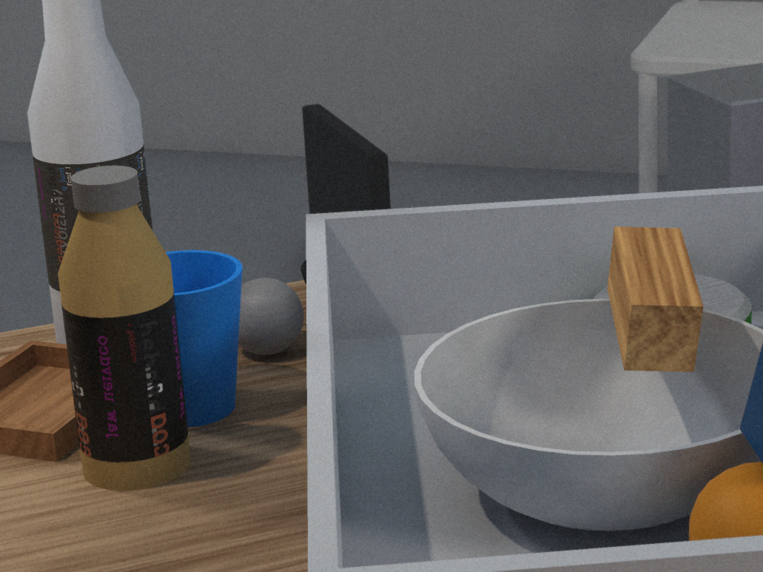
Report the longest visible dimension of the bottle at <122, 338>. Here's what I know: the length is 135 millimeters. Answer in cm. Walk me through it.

True size ≈ 13.5 cm (your figure)
So the length is 13.5 cm.
